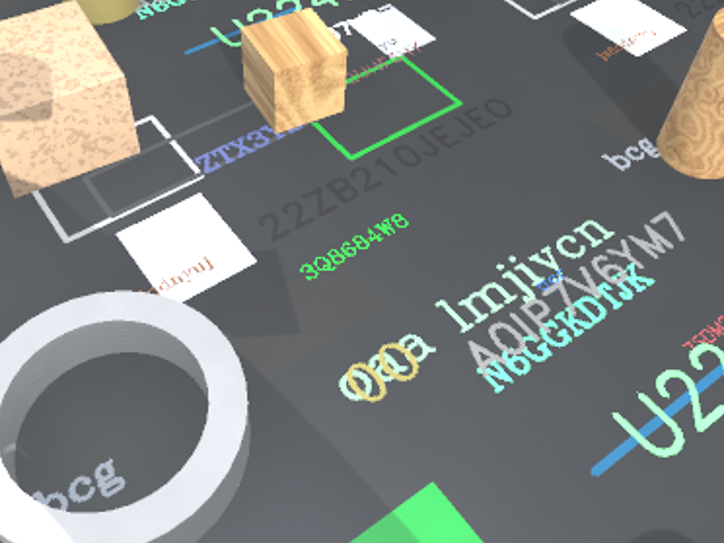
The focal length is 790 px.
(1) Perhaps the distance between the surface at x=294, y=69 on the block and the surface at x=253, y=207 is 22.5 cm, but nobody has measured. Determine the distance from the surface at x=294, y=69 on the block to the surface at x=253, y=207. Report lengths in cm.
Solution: 7.2 centimetres.
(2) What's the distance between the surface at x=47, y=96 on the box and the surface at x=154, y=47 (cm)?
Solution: 12 centimetres.
